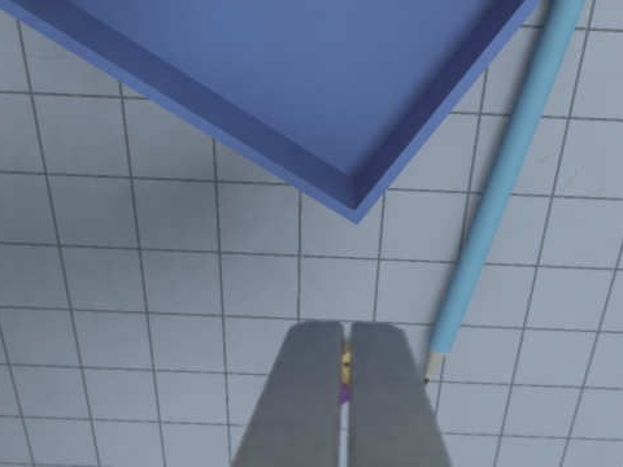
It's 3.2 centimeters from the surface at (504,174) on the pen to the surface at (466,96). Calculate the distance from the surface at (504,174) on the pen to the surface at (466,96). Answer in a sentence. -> I'll go with the given 3.2 centimeters.
